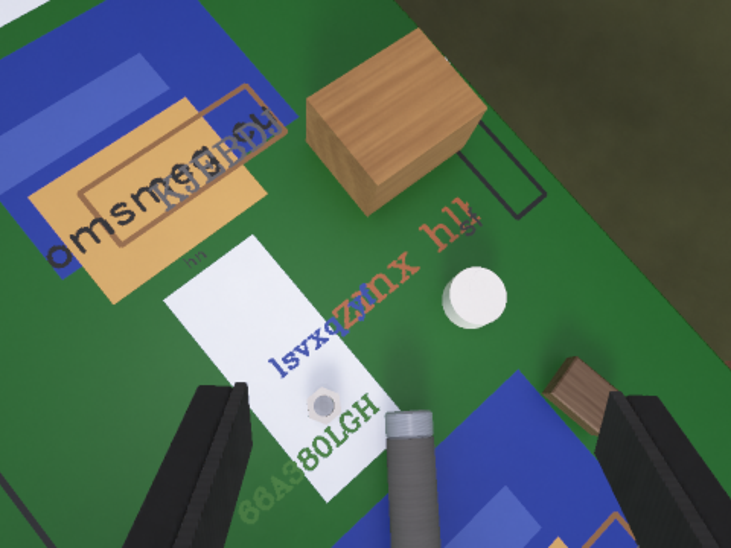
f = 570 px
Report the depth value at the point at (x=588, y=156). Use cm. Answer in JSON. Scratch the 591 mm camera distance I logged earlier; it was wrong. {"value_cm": 77.2}
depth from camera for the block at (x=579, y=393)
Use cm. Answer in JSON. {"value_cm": 23.2}
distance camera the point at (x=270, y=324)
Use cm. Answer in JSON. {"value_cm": 23.6}
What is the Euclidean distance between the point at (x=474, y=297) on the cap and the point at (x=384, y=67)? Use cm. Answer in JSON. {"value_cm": 10}
